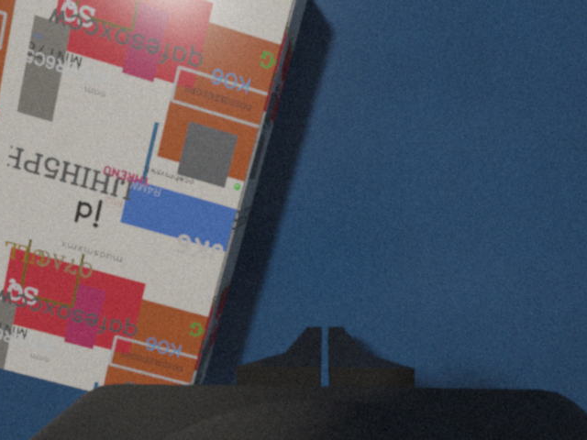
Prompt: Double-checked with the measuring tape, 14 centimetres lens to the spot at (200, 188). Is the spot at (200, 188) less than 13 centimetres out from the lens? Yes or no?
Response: no

